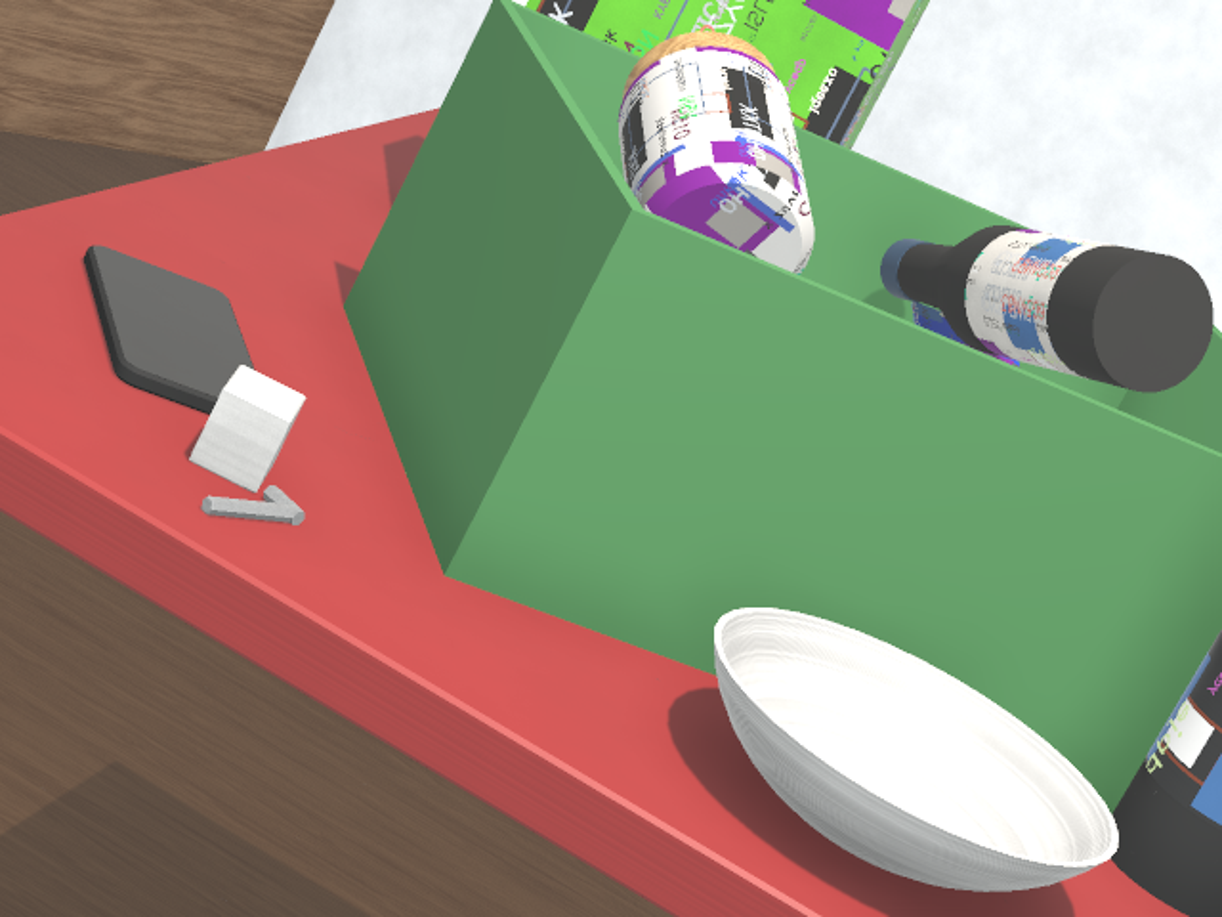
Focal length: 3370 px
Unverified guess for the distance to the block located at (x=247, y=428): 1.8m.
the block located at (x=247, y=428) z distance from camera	1.3m.
